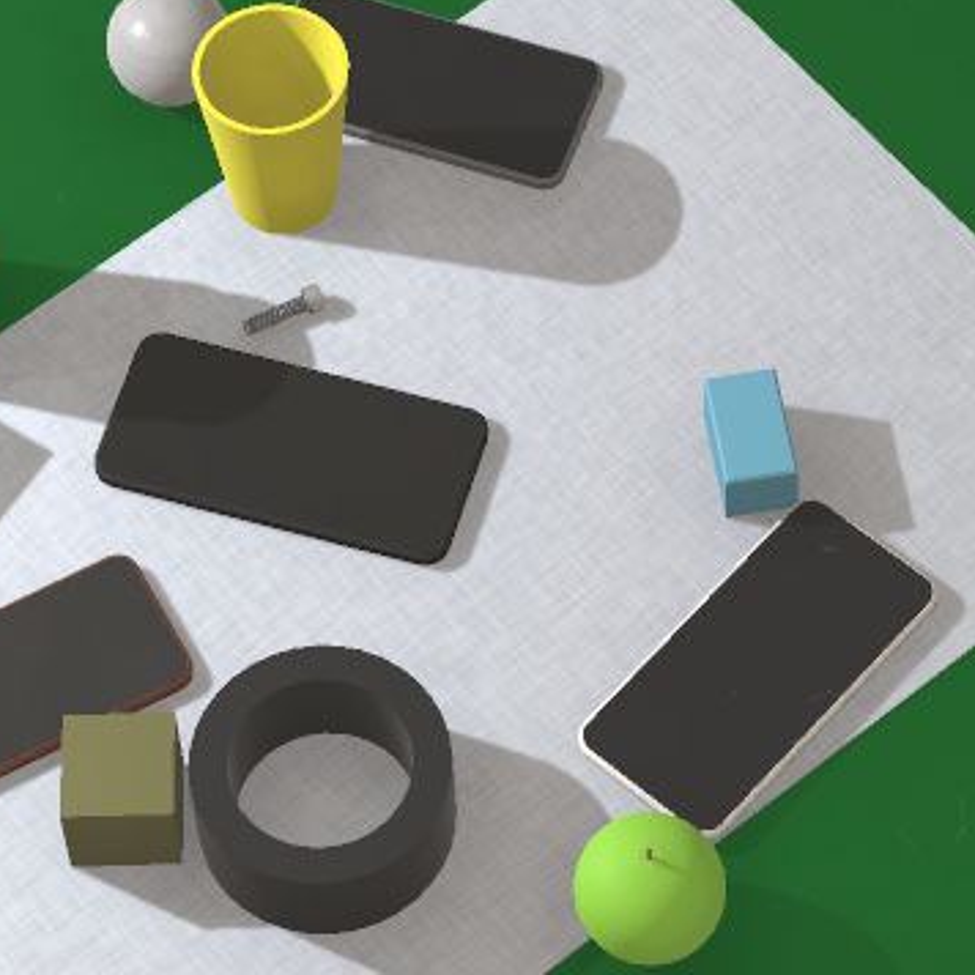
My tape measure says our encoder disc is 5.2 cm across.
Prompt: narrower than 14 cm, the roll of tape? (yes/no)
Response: Yes.

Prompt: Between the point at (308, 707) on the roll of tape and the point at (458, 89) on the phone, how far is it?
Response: 33 cm.

